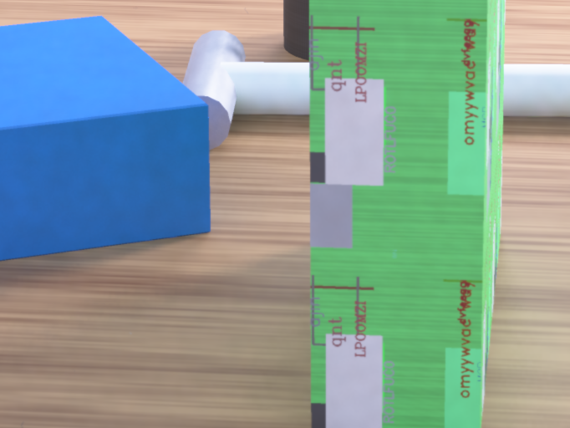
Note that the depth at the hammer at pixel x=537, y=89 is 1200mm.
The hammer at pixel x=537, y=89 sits 1200mm from the camera.
